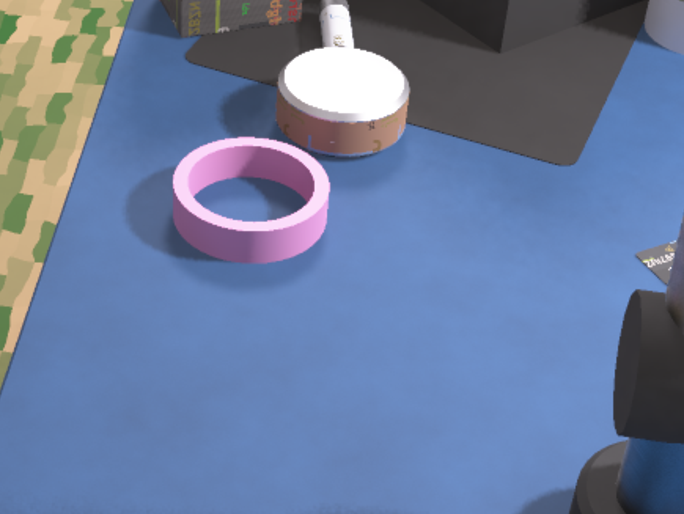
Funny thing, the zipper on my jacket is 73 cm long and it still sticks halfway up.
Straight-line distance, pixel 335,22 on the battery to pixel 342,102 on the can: 12.3 cm.
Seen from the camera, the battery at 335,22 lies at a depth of 105.5 cm.
